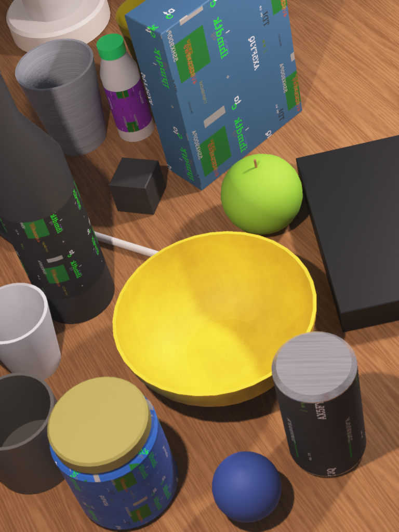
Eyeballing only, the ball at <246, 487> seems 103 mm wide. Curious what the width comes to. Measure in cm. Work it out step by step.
Depth ~ 80.3 cm
Edges: (212, 486), (281, 486)
Span in the image = 281 - 212 = 69 px
Focal length ~ 1000 px
Physical span = depth * span in the image / focal length = 80.3 * 69 / 1000 = 5.5 cm
